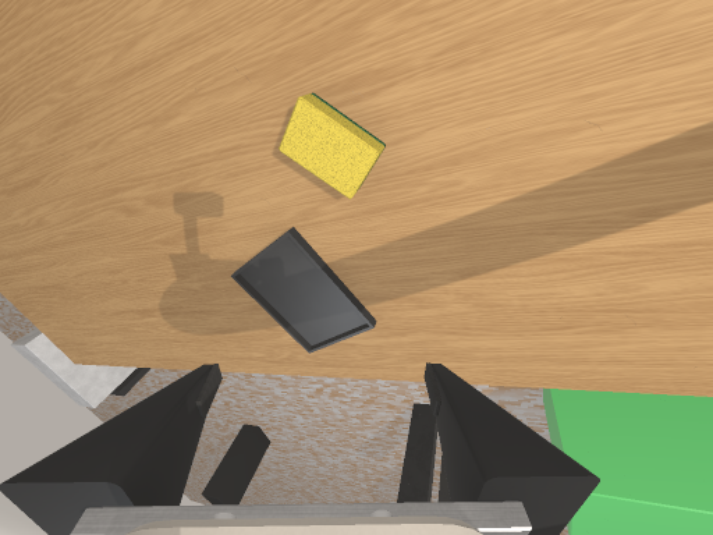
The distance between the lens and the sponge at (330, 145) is 31.3 cm.
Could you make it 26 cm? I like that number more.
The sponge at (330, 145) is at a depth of 31.3 cm.
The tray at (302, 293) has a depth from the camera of 48.5 cm.
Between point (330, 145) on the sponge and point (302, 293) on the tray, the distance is 24.1 cm.
